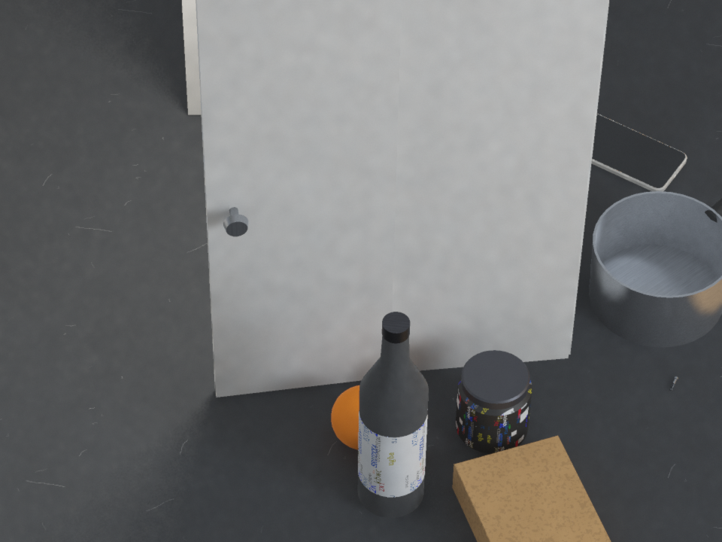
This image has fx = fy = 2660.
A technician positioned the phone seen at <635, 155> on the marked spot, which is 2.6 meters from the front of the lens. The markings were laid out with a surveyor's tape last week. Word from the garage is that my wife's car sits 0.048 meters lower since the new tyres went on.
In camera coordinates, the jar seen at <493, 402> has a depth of 2.3 meters.
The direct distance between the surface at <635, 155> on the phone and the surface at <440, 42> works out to 0.5 meters.
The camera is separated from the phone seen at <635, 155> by 2.6 meters.
